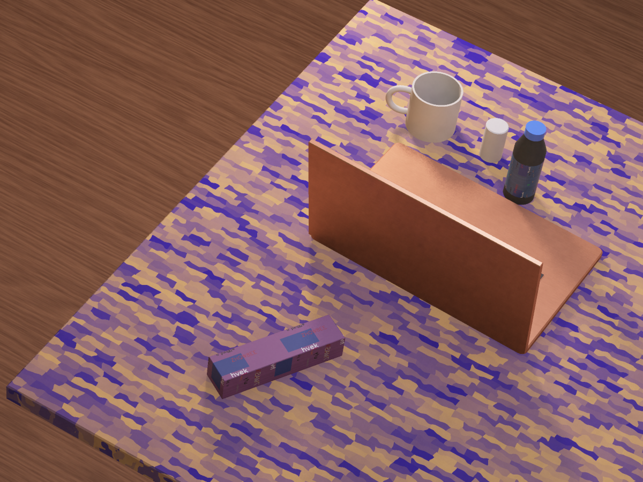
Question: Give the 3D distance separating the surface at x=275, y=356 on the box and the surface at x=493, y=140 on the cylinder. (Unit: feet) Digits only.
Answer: 1.8

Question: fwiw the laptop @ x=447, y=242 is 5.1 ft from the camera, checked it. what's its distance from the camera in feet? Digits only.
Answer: 5.1

